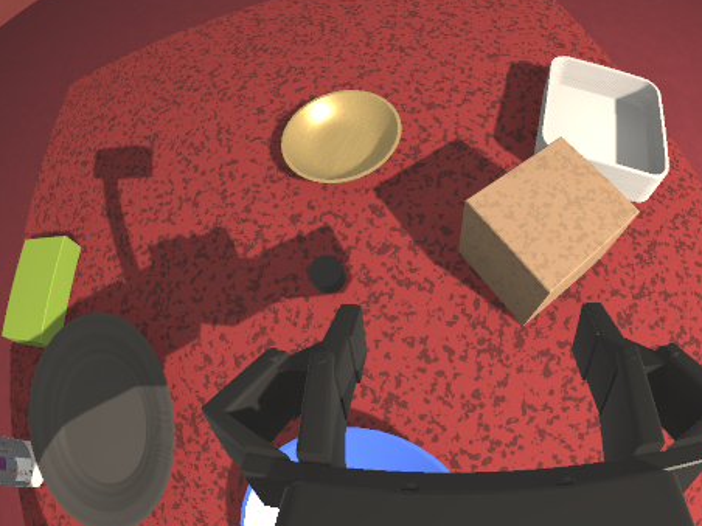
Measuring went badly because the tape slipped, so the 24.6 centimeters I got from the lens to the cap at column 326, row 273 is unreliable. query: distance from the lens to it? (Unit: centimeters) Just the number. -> 28.9
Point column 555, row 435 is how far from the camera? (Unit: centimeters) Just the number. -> 22.9
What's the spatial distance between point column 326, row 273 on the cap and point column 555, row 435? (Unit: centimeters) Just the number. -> 19.2
